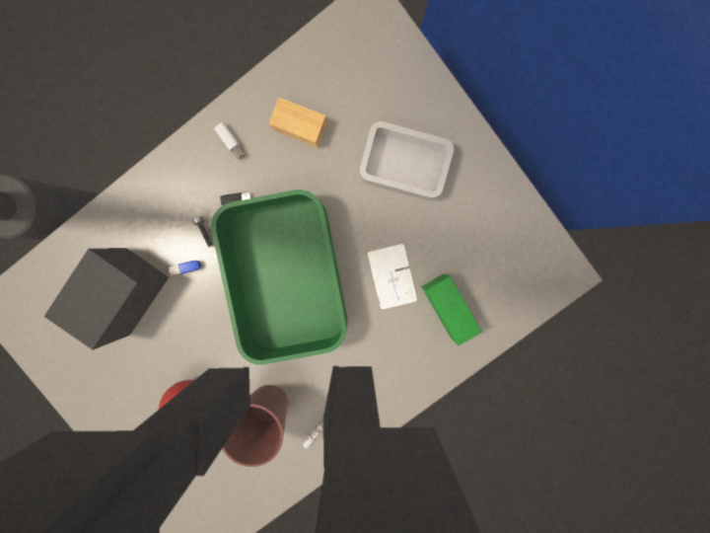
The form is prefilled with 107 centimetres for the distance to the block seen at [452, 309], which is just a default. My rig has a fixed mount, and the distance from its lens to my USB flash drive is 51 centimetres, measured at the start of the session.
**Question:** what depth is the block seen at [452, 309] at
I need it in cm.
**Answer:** Its depth is about 43.9 centimeters.

